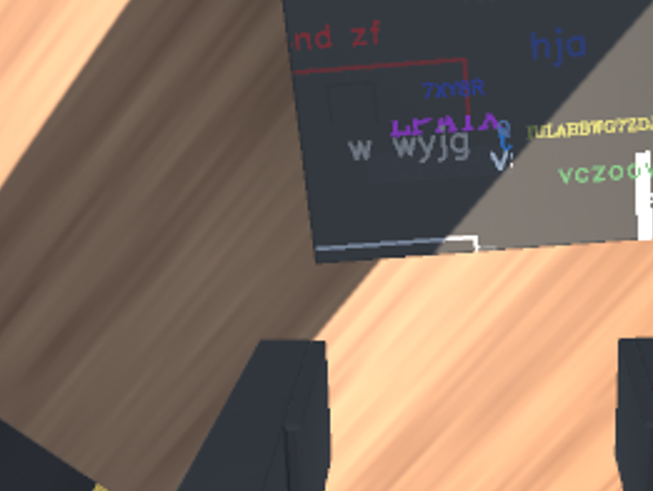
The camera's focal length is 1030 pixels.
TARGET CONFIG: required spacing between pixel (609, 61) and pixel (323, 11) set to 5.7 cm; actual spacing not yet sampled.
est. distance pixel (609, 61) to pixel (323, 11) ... 6.3 cm.
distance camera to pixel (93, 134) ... 27.5 cm.
